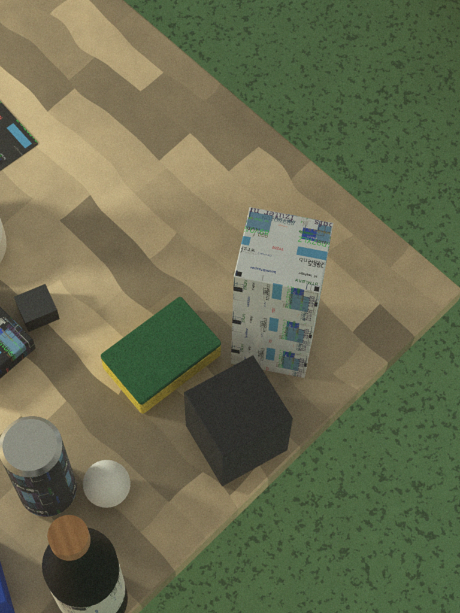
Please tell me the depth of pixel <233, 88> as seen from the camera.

approx. 243 centimetres

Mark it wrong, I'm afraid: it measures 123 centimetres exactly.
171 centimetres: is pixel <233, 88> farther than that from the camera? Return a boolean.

false

